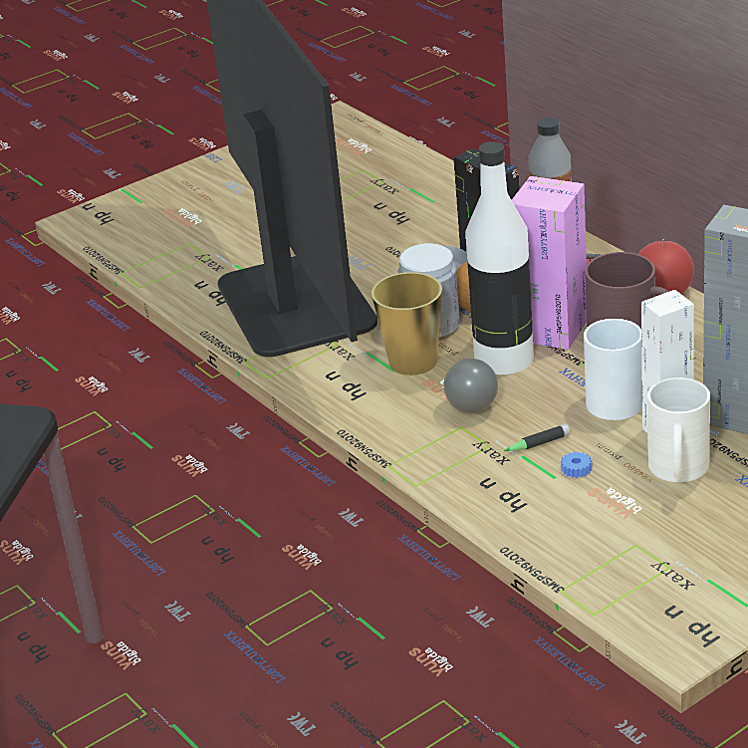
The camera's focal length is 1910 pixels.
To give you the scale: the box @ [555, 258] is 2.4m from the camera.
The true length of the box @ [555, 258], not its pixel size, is 0.2m.
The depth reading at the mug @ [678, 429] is 2.2m.
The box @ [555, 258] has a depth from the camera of 2.4m.
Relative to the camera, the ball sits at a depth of 2.3m.
